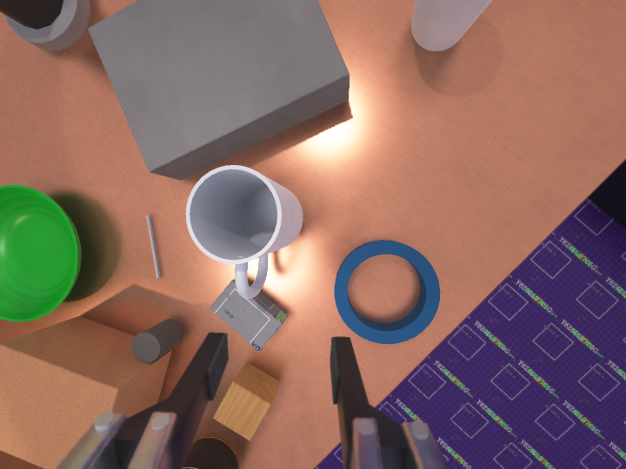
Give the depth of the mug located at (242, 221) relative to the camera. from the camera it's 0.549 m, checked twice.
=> 0.549 m.
